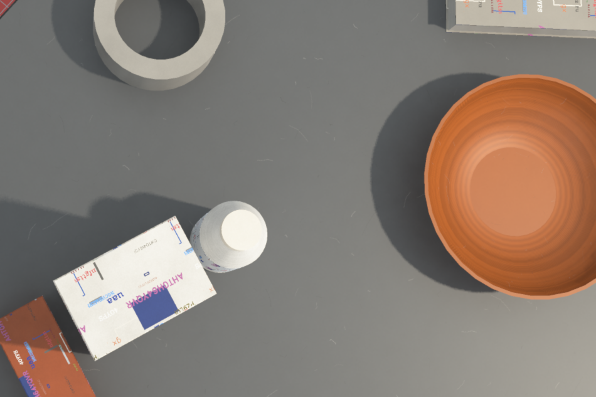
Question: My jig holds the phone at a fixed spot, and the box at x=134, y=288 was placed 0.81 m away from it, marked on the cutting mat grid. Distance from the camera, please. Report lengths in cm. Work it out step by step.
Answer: Distance ≈ 81.0 cm (given)
So the depth is 81.0 cm.
